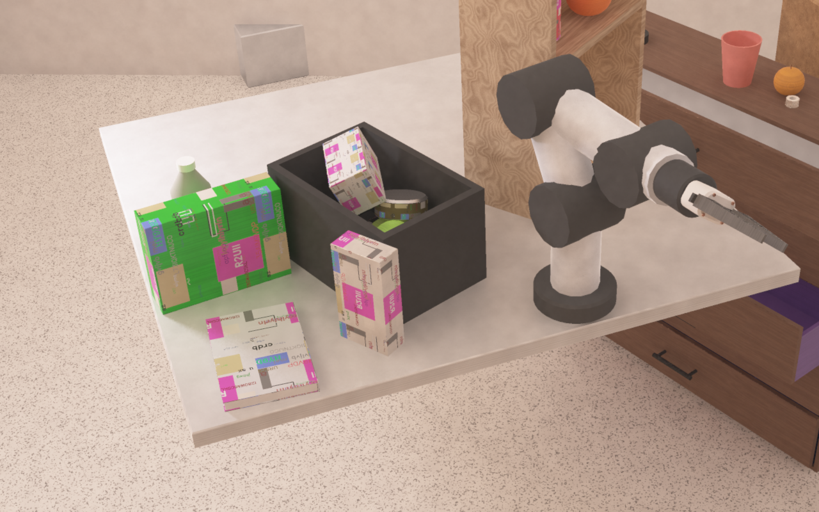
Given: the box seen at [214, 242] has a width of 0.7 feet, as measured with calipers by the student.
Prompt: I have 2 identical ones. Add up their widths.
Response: 1.4 feet

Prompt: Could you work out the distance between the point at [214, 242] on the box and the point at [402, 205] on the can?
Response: 0.9 feet

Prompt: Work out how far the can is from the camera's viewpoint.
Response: 6 feet

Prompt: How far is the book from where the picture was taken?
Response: 5.7 feet

